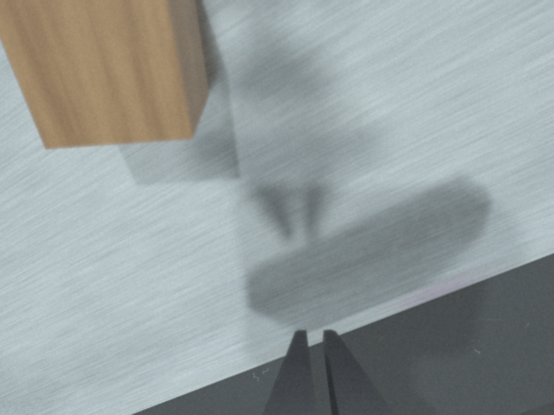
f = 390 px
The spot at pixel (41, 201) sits 10cm from the camera.
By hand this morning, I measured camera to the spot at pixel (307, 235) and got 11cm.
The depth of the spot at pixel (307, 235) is 11cm.
